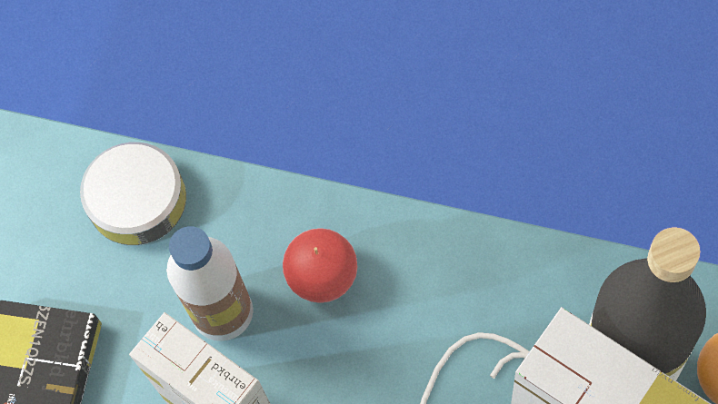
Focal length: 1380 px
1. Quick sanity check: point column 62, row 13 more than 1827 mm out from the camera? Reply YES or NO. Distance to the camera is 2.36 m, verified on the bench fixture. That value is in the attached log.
YES
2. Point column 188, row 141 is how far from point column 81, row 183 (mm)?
993 mm
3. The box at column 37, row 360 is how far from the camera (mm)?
1203 mm
